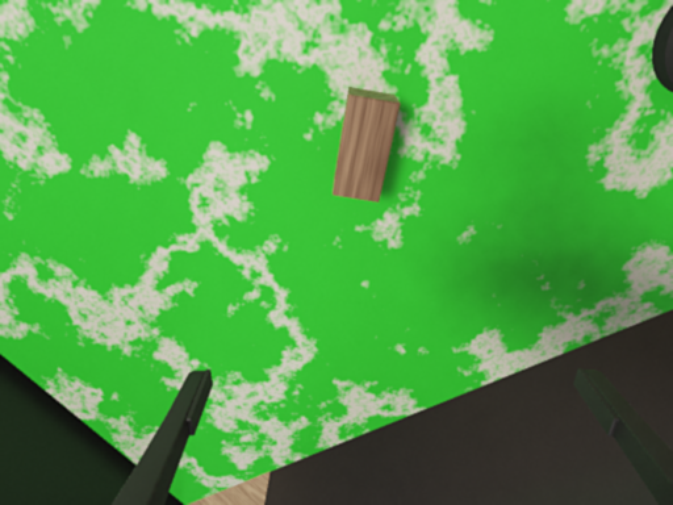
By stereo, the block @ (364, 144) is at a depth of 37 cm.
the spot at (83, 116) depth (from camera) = 41.9 cm.
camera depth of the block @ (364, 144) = 37 cm.
